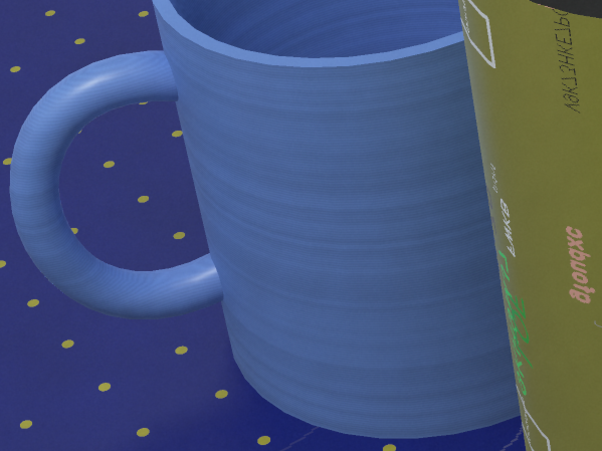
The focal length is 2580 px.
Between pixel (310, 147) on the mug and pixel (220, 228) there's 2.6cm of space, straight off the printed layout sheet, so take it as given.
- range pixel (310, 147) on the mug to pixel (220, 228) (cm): 2.6
